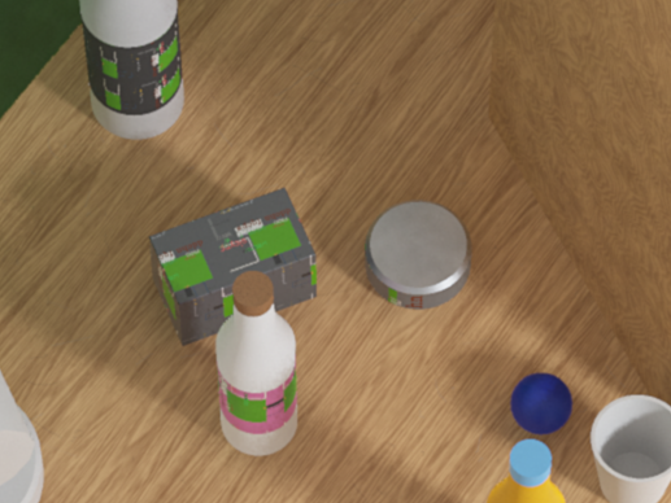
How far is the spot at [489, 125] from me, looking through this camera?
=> 3.41 m
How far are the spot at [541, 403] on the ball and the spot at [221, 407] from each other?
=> 0.25 m
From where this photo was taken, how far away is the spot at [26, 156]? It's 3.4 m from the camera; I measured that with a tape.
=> 3.4 m
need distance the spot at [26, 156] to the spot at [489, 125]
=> 0.38 m
